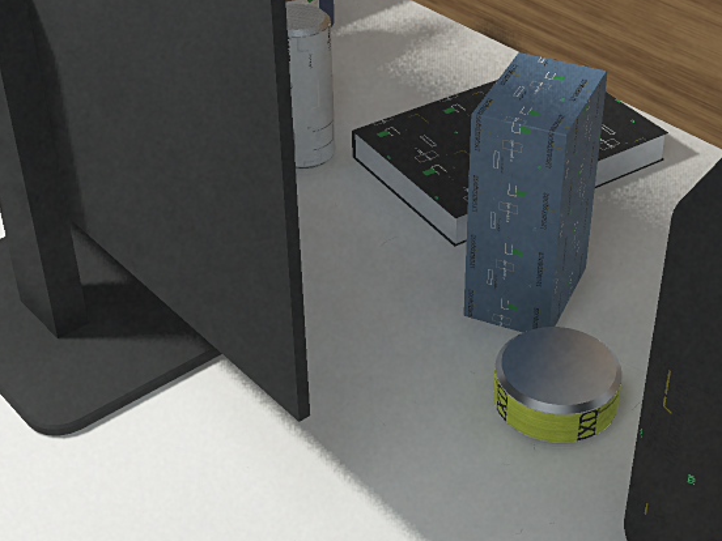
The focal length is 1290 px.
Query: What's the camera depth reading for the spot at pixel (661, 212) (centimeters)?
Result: 105.1 cm
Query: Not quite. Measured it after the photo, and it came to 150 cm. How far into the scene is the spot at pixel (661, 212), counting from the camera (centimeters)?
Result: 150 cm
